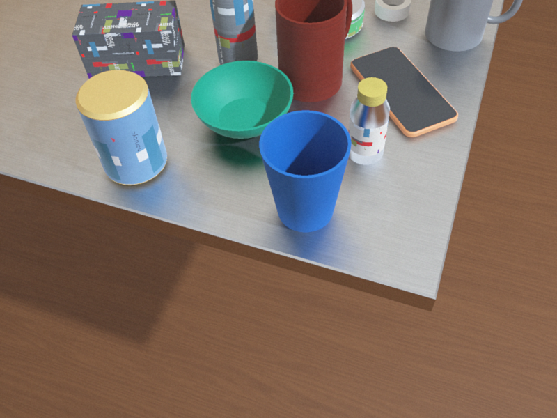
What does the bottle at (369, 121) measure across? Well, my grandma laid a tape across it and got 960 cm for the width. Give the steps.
960 cm can't be right, so I'll go by the picture.
Distance ≈ 62.0 cm
Edge pixels: (350, 119), (387, 122)
Span in pixels = √((387 − 350)² + (122 − 119)²) = 37 px
Focal length ≈ 580 px
Physical span = distance × span in pixels ÷ focal length = 62.0 × 37 ÷ 580 = 4.0 cm
